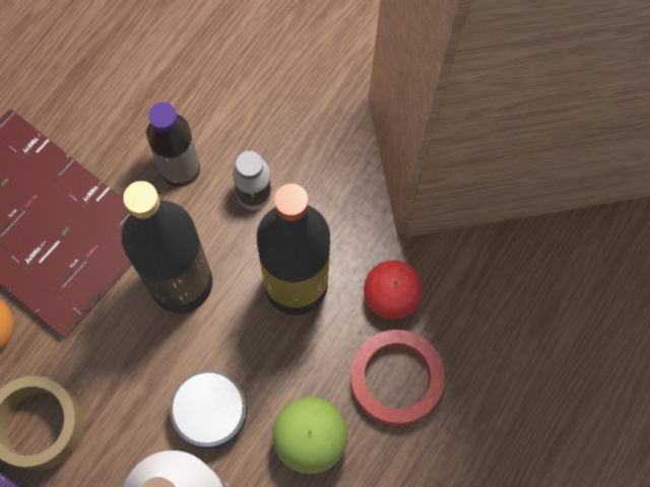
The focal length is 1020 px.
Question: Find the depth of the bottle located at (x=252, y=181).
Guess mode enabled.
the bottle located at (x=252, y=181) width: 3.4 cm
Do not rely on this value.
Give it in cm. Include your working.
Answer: True size ≈ 4.1 cm
Edges: (234, 183), (269, 177)
Size in the image = √((269 − 234)² + (183 − 177)²) = 36 px
Depth = focal length × true size / size in the image = 1020 × 4.1 / 36 = 116.2 cm
